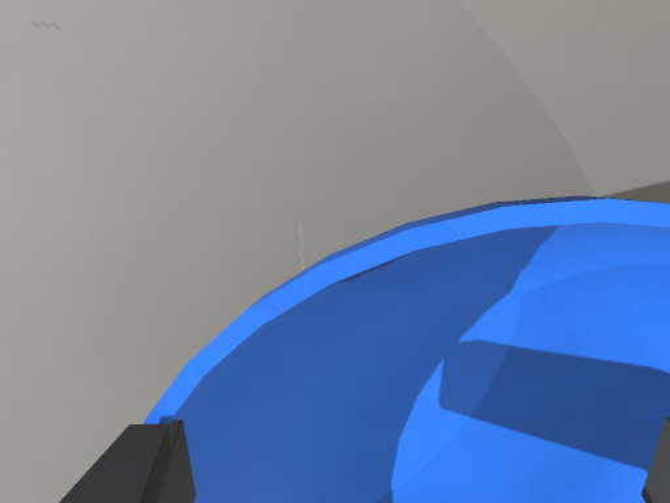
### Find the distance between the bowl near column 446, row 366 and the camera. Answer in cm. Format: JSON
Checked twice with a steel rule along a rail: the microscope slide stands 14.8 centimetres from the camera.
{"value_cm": 12.4}

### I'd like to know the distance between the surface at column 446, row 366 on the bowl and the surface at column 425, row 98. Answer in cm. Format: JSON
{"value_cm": 5.3}

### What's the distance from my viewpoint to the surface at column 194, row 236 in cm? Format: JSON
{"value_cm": 11.5}

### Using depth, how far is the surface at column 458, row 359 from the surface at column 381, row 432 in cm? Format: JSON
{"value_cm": 2.4}

